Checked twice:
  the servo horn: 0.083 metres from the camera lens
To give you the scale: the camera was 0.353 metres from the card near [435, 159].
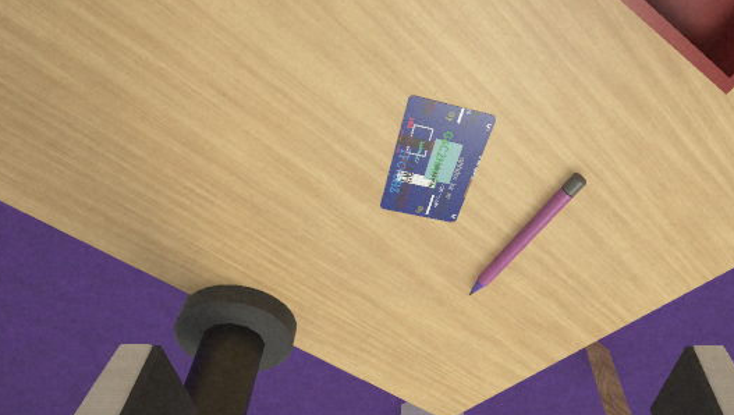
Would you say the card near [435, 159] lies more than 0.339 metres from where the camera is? Yes
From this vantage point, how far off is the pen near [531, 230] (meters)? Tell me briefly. It's 0.373 metres away.
